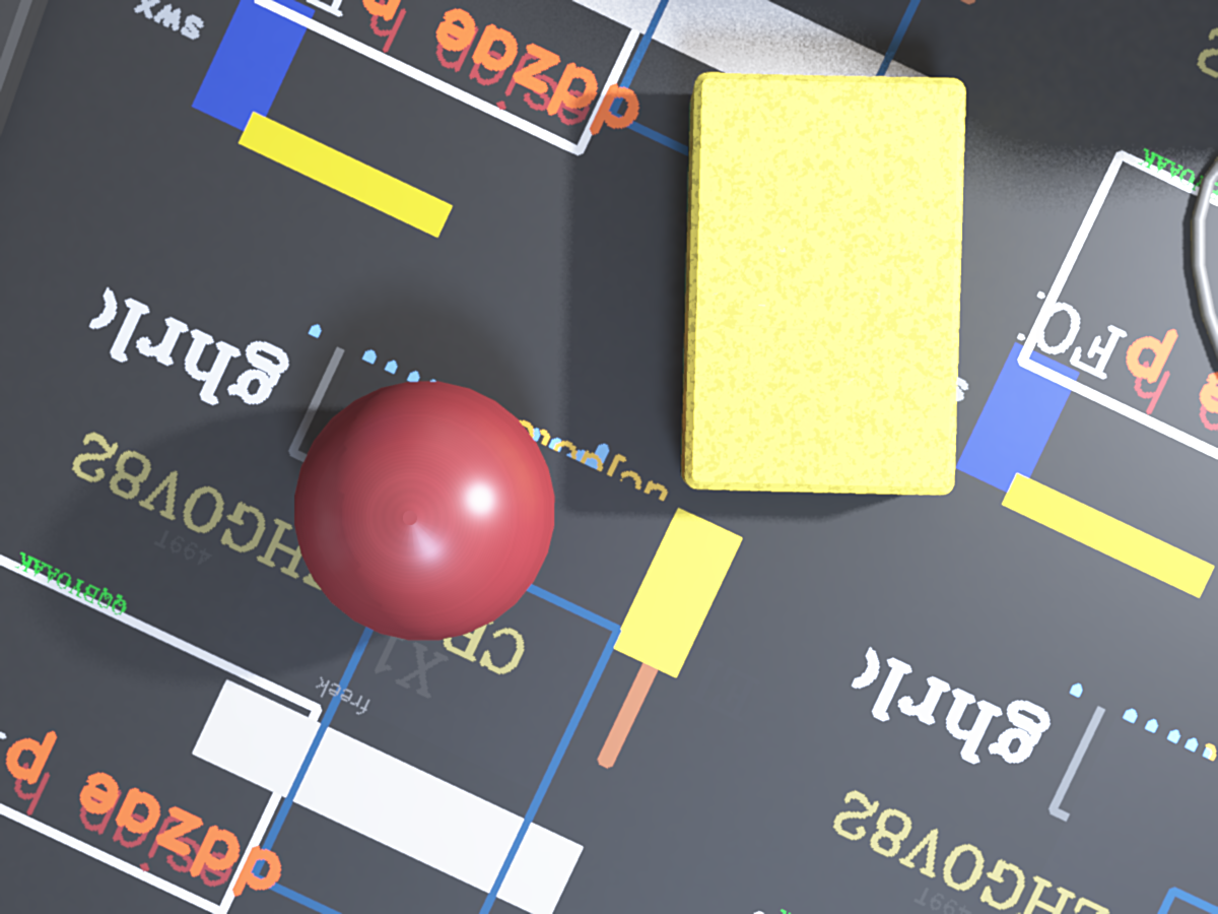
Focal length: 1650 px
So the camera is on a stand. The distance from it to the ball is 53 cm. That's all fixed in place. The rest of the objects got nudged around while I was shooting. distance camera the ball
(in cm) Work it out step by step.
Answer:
Depth: about 53.0 cm (as stated)
No estimate is needed, so the answer is 53.0 cm.
